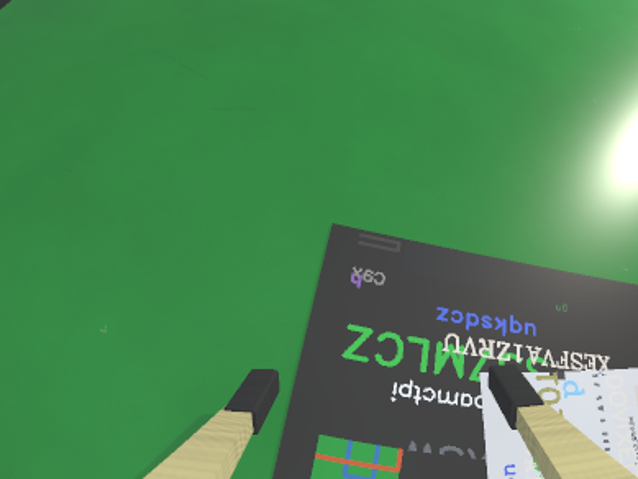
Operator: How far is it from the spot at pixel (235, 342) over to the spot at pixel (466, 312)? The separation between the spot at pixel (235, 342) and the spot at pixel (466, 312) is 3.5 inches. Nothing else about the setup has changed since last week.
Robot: 3.5 inches.
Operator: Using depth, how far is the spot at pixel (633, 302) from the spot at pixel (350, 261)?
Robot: Approx. 5.2 inches.
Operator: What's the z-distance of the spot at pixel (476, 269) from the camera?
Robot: Approx. 8 inches.
